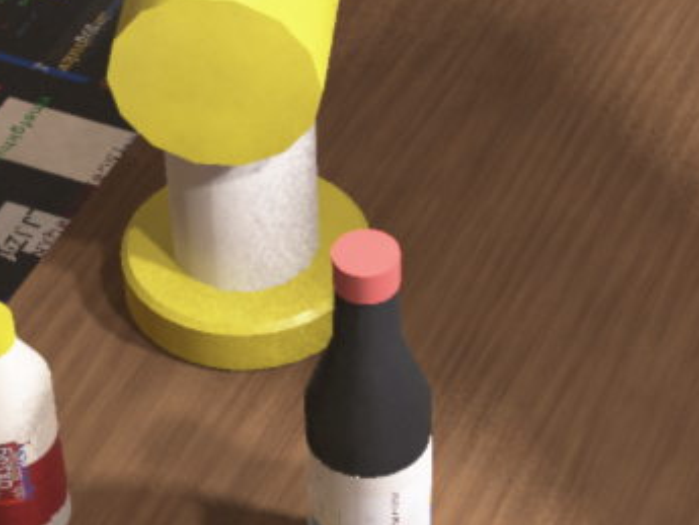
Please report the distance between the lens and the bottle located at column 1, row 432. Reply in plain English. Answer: Roughly 44.4 inches.
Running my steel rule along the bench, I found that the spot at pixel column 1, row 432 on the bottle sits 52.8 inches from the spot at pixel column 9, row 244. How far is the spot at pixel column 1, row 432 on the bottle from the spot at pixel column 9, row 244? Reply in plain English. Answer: 52.8 inches, going by the figure you gave.
